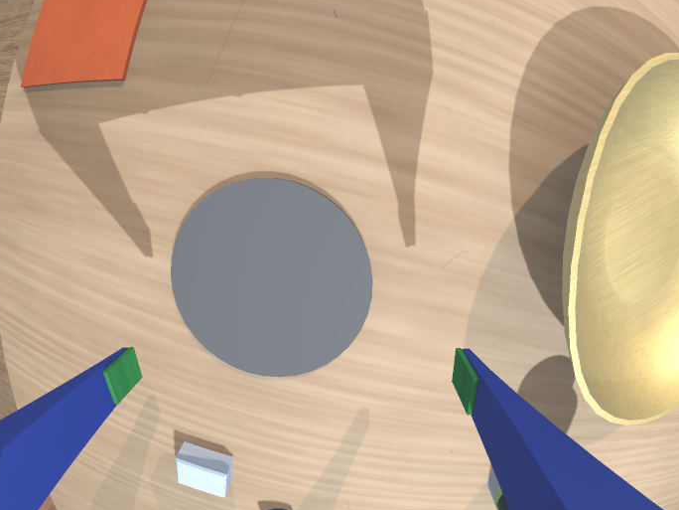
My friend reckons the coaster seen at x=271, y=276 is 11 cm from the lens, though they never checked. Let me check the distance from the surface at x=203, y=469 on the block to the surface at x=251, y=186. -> 14.8 cm
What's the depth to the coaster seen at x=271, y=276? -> 14 cm
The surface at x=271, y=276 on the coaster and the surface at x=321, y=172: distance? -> 4.7 cm
